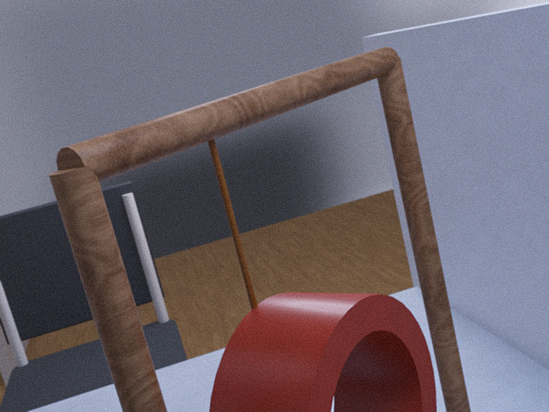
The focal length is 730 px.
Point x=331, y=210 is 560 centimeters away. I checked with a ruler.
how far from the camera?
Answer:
560 centimeters.
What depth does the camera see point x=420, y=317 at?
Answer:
Approx. 98.3 centimeters.
